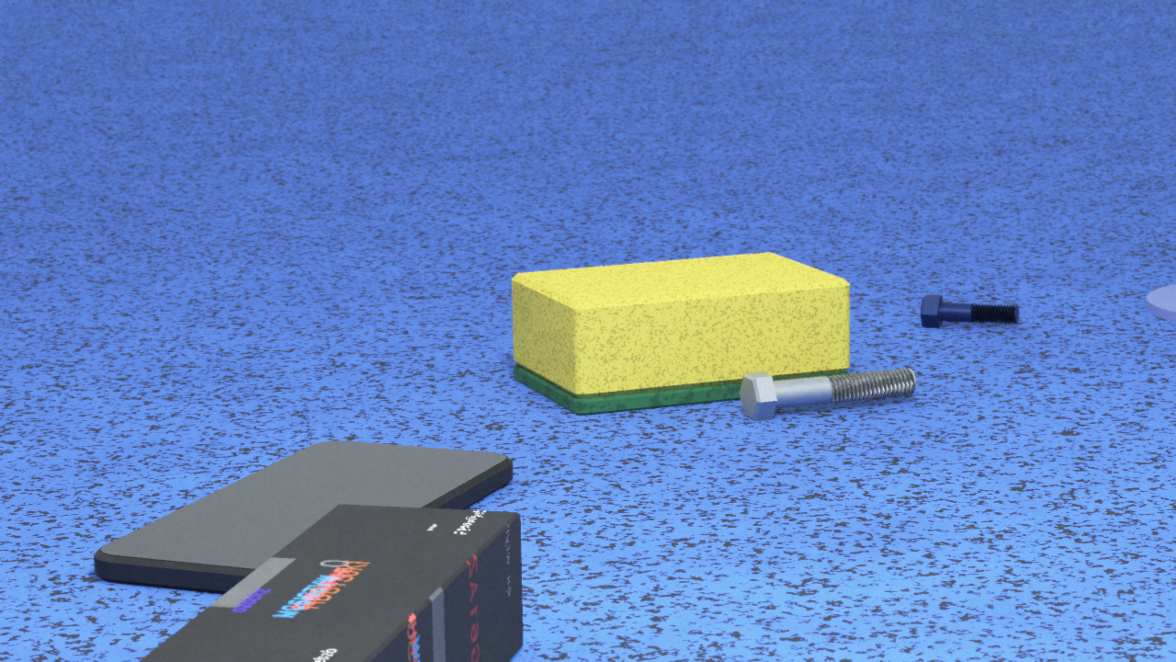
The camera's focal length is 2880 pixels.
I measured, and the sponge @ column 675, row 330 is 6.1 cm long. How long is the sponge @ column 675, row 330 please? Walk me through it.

Real size ≈ 6.1 cm (given)
Answer: 6.1 cm
